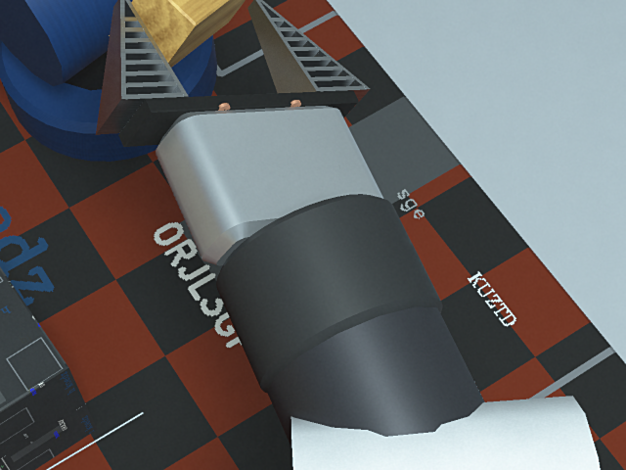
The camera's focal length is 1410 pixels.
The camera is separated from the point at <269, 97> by 21 inches.
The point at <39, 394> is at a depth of 24 inches.
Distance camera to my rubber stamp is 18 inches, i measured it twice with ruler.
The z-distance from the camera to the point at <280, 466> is 26 inches.
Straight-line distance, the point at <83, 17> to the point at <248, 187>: 8 inches.
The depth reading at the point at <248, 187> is 19 inches.
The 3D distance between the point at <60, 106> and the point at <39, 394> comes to 7 inches.
